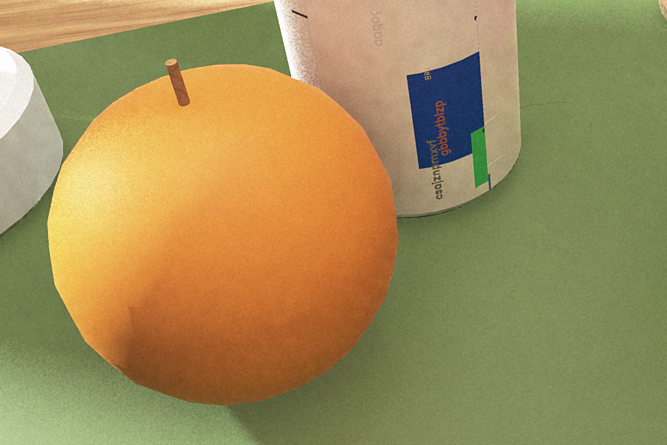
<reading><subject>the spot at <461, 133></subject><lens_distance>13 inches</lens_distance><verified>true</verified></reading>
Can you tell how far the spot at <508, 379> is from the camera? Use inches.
approximately 12 inches
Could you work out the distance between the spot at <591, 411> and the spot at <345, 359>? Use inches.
approximately 3 inches
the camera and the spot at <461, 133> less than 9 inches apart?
no
